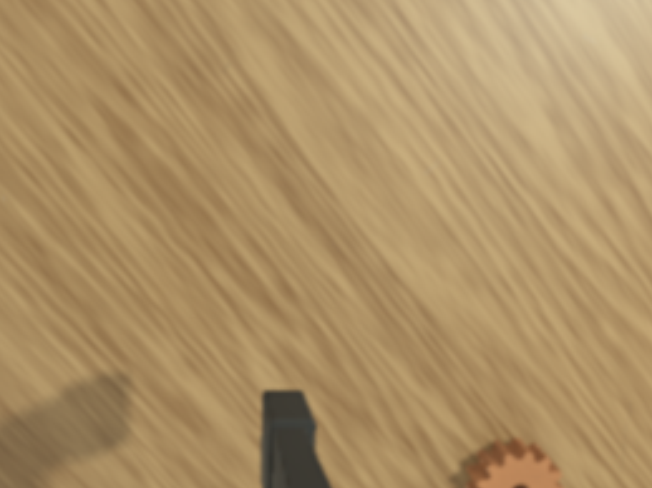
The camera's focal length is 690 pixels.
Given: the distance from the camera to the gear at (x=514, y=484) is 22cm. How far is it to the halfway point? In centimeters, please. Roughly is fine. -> 11
